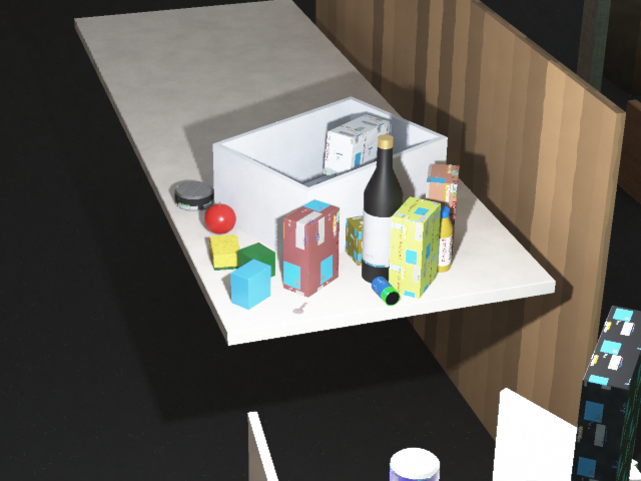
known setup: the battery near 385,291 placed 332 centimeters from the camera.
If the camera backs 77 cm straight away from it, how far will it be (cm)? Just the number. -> 409
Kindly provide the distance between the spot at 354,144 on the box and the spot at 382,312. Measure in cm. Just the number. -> 52
